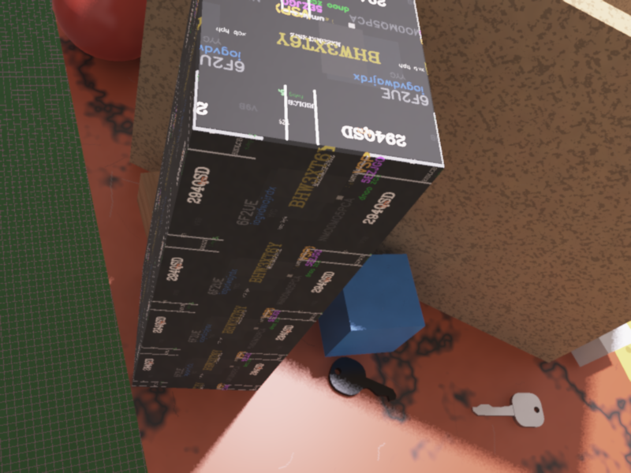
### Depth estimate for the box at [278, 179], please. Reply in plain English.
The camera is 0.171 meters from the box at [278, 179].

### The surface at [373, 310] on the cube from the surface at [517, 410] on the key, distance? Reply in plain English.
I'd say 0.123 meters.

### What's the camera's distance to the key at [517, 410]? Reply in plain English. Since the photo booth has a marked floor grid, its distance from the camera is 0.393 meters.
0.393 meters from the camera.

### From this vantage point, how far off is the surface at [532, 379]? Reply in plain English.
0.411 meters.

